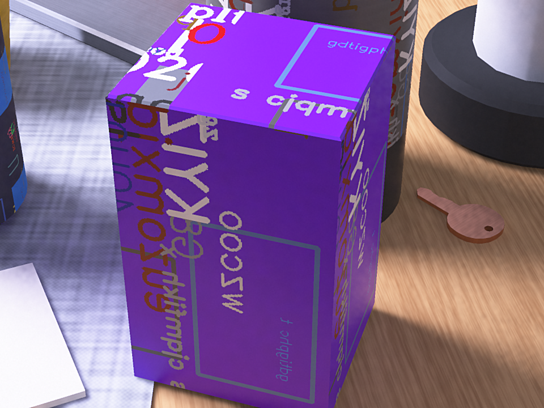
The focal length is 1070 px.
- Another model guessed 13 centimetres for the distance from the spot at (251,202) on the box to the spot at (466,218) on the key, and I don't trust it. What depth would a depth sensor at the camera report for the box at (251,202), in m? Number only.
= 0.333
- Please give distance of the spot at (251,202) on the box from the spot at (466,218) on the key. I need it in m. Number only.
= 0.172
